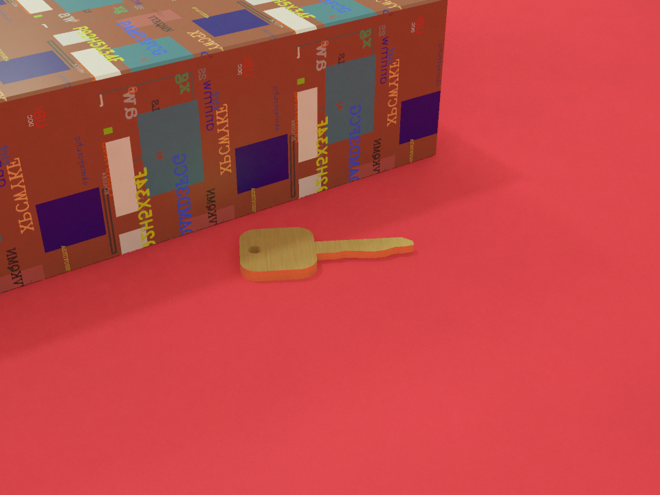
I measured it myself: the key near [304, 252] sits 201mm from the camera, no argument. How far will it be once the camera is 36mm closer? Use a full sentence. Going by the figure you gave, it's 165mm.
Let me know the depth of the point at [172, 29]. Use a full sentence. The camera sees the point at [172, 29] at a depth of 202mm.
